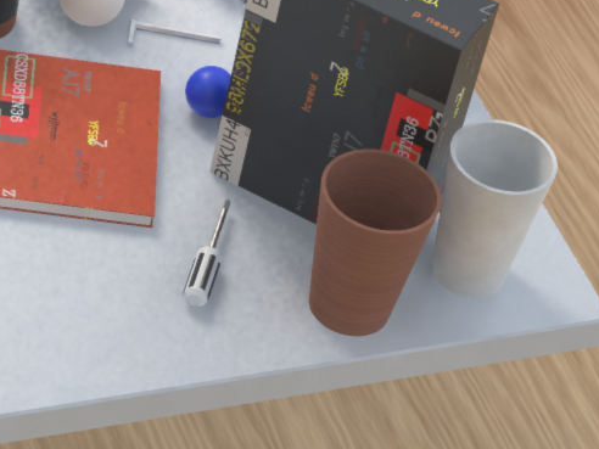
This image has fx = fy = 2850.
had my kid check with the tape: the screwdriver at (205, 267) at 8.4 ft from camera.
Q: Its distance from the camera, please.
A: 8.4 ft
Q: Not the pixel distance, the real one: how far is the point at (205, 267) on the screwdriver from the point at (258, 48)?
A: 0.7 ft
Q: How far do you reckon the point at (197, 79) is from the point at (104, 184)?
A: 0.5 ft
